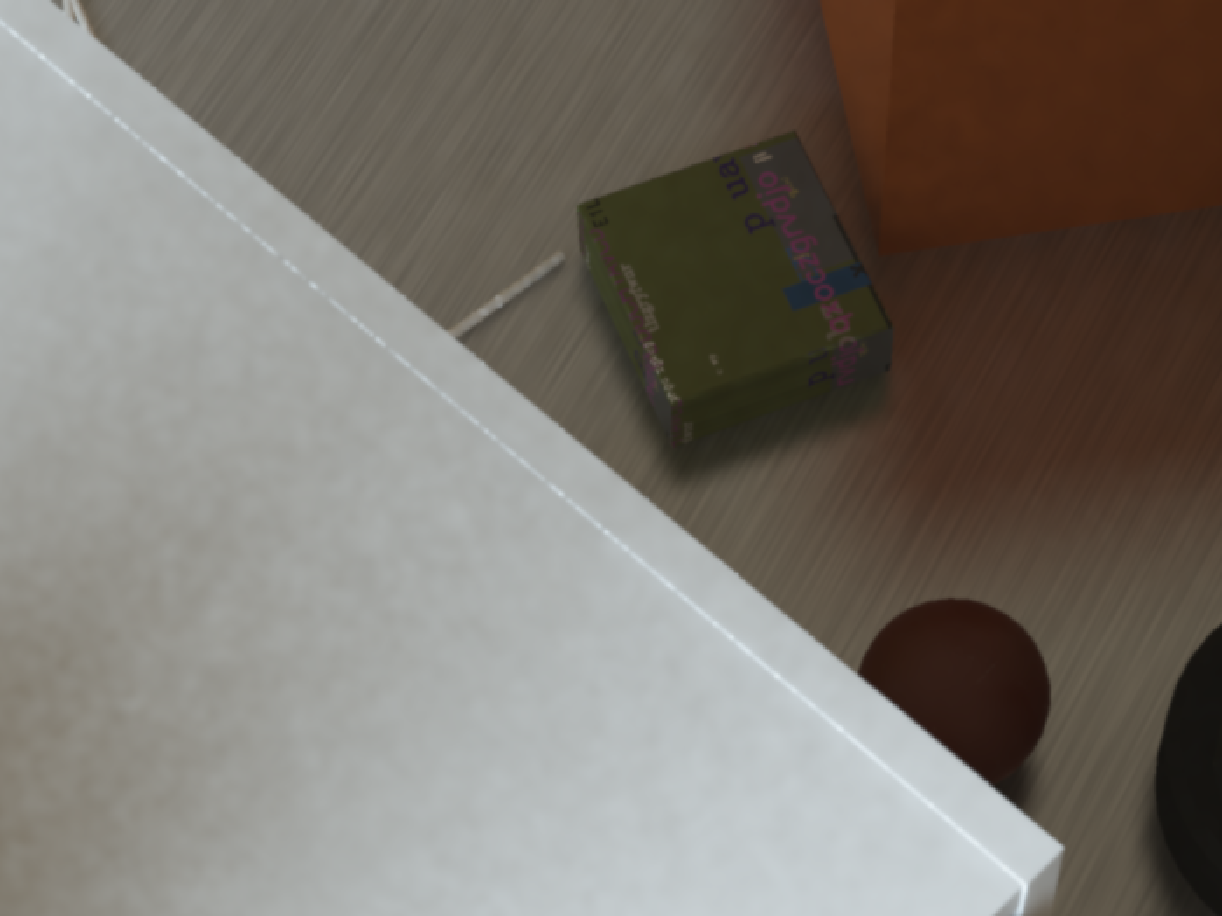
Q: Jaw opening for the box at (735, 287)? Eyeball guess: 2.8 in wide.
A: Approximately 3 in
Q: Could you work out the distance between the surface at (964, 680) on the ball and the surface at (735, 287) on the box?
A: Approximately 6.5 in
